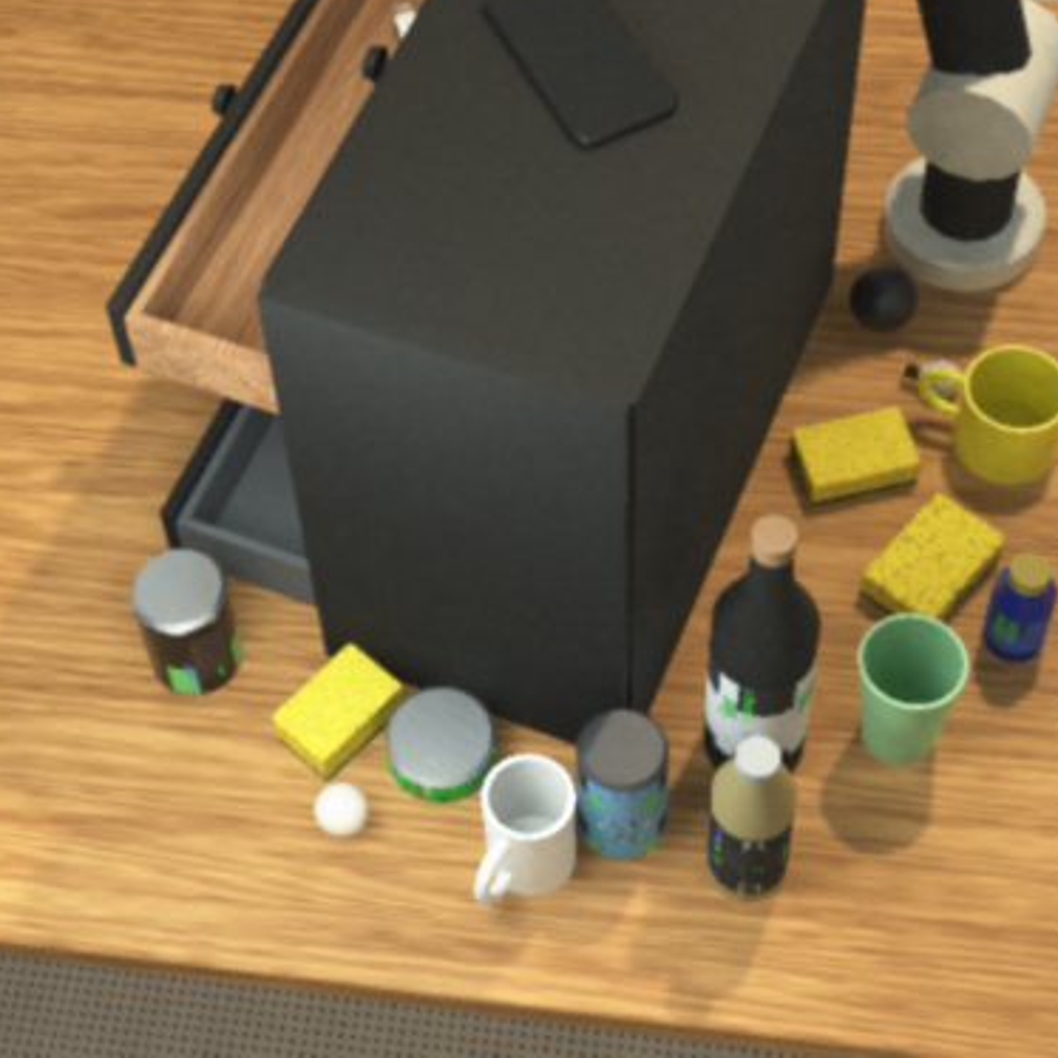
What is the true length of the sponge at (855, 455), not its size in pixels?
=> Approx. 0.09 meters
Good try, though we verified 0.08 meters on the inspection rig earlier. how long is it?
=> 0.08 meters
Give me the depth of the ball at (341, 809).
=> Approx. 1.56 meters
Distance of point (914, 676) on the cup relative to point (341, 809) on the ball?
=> Approx. 0.37 meters
